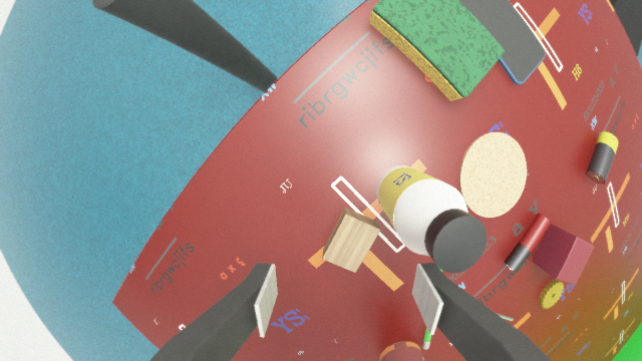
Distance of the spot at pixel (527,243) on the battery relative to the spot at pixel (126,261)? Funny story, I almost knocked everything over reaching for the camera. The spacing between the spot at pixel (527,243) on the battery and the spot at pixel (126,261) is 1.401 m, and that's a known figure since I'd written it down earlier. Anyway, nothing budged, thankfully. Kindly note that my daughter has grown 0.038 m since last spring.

It's 1.401 m.

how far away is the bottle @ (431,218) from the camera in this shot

Depth: 0.095 m.

